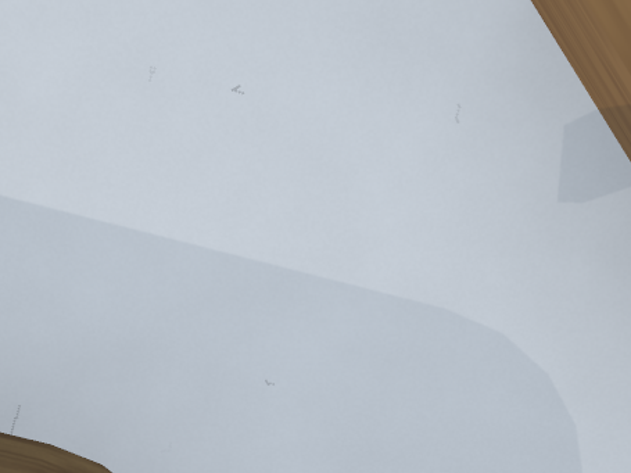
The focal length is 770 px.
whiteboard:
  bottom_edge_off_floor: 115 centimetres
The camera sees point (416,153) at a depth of 15.2 centimetres.
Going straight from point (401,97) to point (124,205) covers 5.8 centimetres.
